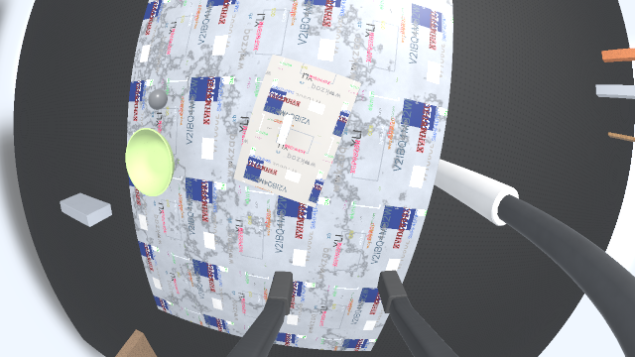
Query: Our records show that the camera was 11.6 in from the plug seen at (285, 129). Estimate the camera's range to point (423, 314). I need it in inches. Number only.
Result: 43.6
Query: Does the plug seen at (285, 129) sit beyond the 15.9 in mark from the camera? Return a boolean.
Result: False
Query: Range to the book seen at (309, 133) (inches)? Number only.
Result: 12.1
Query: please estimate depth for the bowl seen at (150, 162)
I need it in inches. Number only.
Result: 12.9
